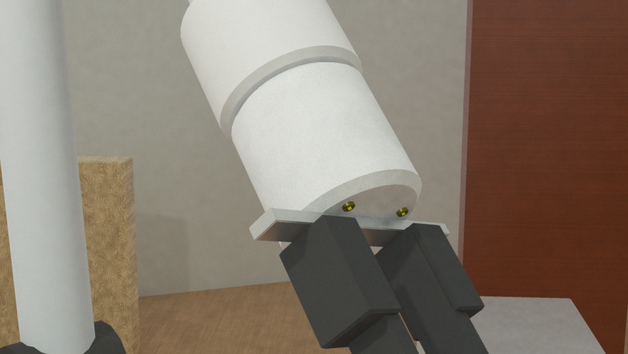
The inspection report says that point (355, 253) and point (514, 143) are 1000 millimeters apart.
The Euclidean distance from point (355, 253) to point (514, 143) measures 1000 millimeters.
